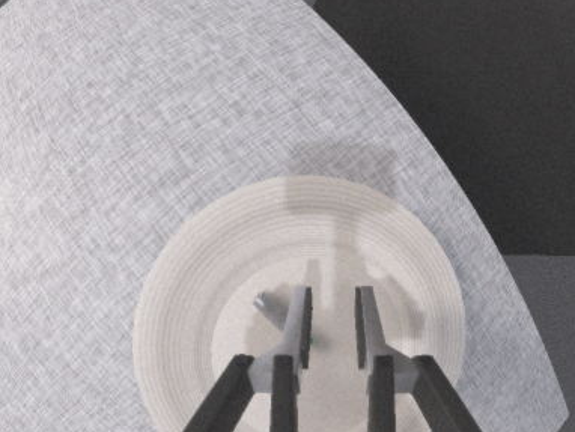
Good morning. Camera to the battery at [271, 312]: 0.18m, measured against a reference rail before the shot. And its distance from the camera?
0.18m
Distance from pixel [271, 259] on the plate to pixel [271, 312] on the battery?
0.032m
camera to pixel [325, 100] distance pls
0.218m
